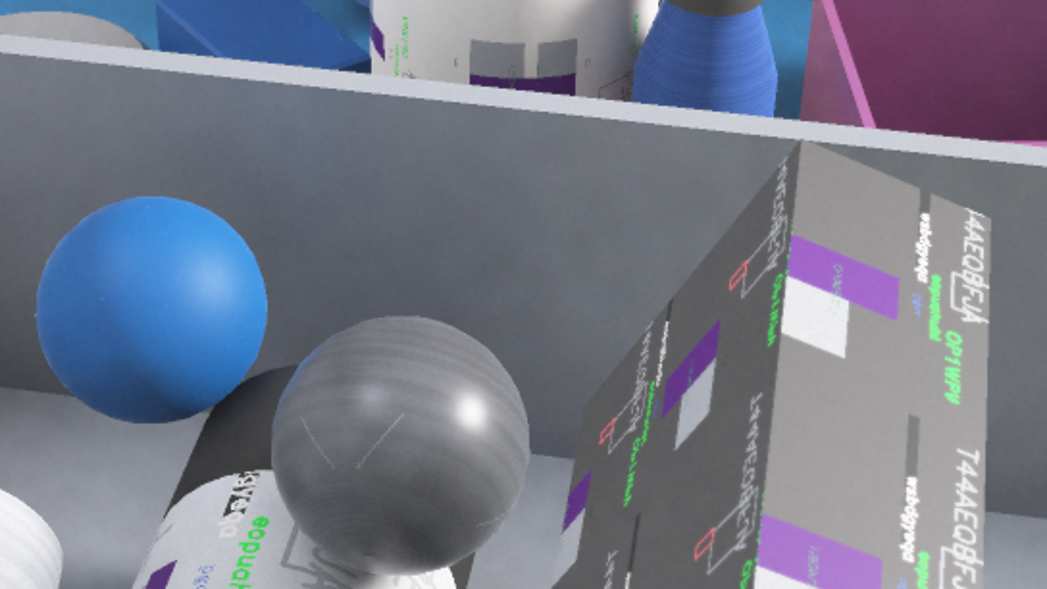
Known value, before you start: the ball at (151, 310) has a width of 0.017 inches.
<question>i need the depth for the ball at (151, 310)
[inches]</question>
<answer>20 inches</answer>
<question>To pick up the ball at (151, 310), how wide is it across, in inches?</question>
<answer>That 0.017 inches doesn't fit this picture. I'd estimate 2.2 inches.</answer>
